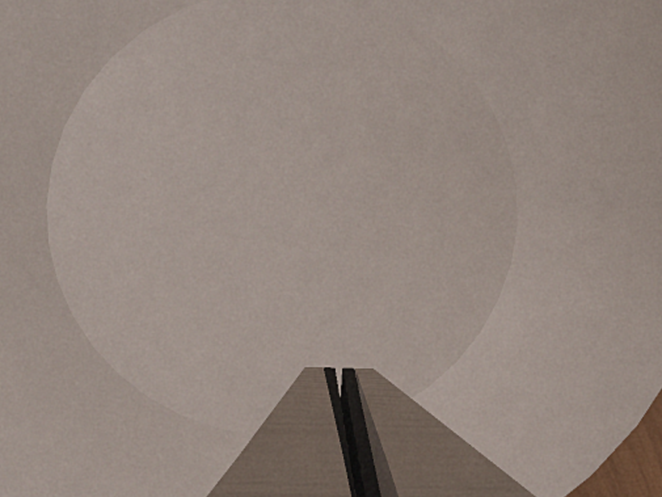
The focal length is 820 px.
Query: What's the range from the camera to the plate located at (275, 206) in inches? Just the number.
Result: 8.3
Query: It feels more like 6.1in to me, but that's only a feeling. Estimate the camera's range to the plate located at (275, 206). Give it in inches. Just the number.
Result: 8.3
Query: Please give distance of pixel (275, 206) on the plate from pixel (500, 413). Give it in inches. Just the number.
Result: 3.4
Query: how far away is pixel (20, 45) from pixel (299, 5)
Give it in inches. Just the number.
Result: 2.6
